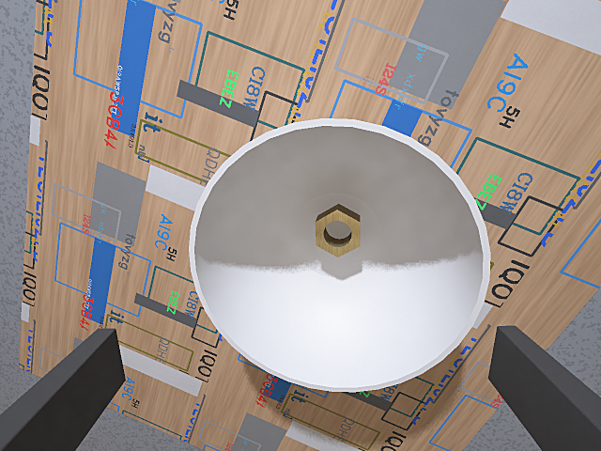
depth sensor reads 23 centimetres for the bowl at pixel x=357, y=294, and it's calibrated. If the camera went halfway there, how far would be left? It works out to 11.5 centimetres.
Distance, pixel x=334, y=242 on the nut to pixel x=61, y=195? 21.4 centimetres
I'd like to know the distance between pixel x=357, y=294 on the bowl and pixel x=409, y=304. 3.7 centimetres
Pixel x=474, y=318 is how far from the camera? Depth: 16.5 centimetres.
